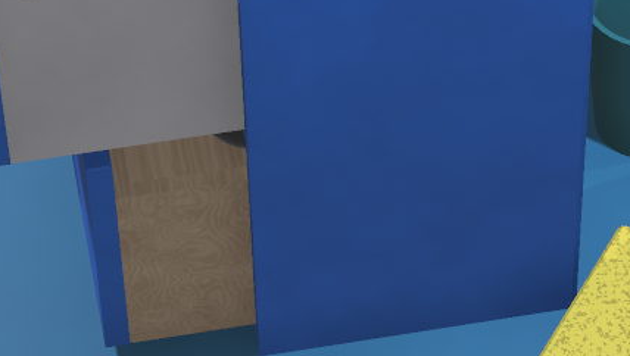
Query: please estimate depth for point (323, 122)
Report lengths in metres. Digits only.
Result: 1.5
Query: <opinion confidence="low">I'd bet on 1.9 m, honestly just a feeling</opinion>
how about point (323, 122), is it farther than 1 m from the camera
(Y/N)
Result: Y
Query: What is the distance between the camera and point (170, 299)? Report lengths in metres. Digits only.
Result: 1.6
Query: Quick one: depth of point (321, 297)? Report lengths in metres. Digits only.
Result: 1.6
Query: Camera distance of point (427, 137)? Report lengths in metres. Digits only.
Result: 1.6
